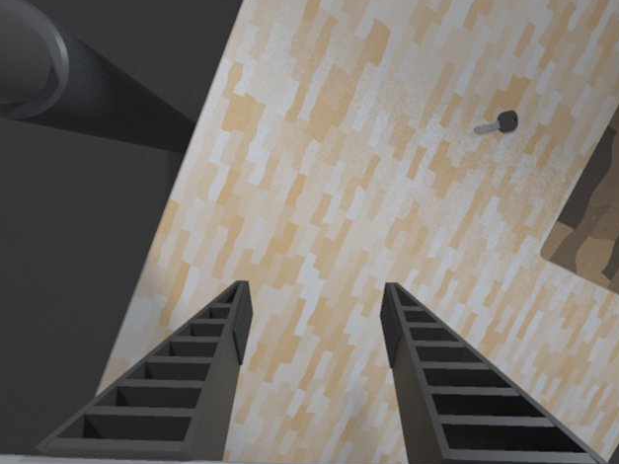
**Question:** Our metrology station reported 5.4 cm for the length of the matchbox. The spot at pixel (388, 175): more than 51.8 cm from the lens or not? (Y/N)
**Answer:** N

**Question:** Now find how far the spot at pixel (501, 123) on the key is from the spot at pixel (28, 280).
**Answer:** A straight line from the spot at pixel (501, 123) on the key to the spot at pixel (28, 280) would be 112.4 cm long.

